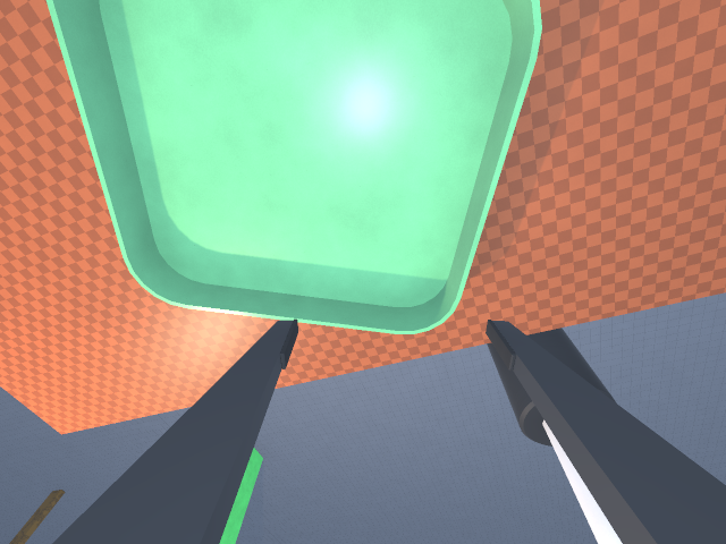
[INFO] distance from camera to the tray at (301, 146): 22 centimetres
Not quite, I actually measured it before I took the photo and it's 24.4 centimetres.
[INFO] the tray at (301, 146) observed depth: 24.4 centimetres
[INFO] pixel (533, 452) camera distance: 172.7 centimetres
